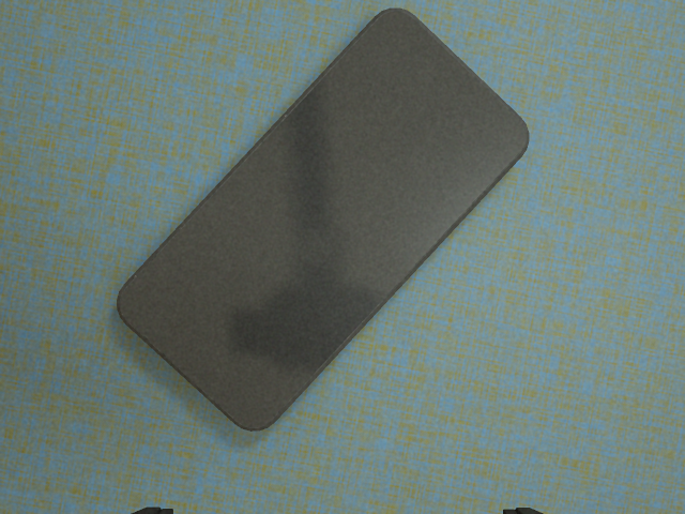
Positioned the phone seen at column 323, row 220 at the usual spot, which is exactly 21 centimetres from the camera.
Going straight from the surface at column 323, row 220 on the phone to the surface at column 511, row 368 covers 9.1 centimetres.
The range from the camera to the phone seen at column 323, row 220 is 21 centimetres.
